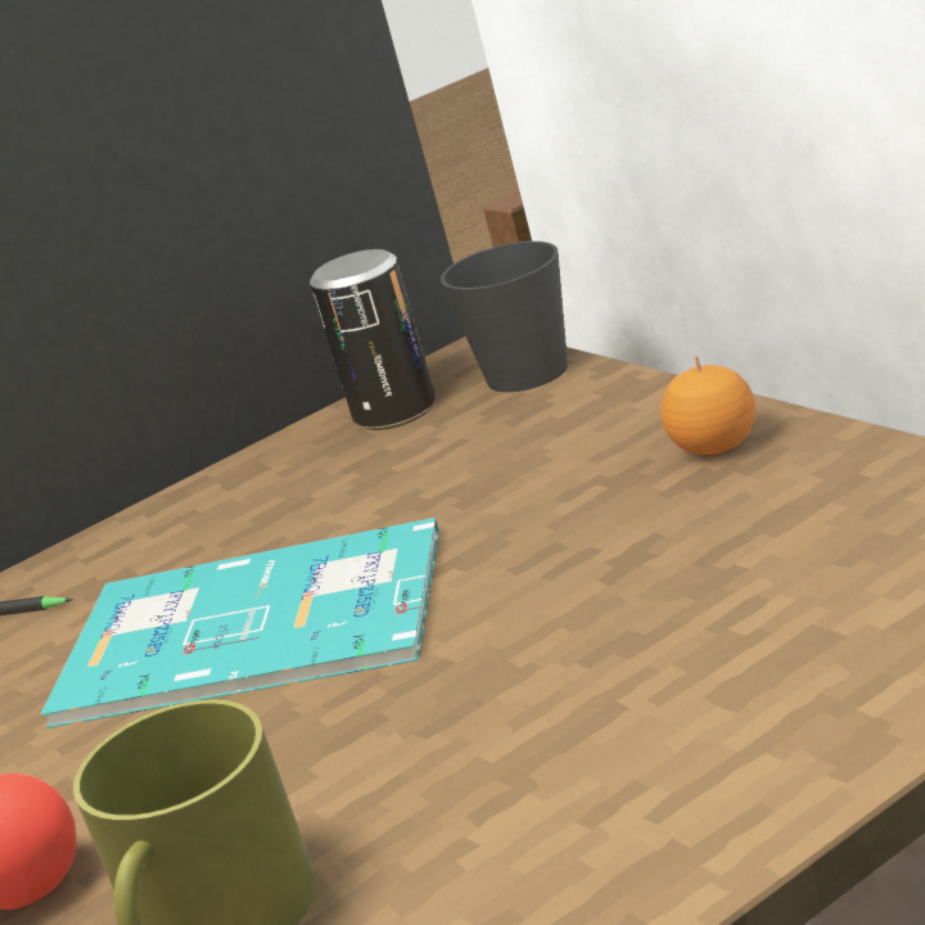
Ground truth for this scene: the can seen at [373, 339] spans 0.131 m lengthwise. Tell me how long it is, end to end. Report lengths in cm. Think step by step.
Real span ≈ 13.1 cm (from the question)
No estimate is needed, so the answer is 13.1 cm.
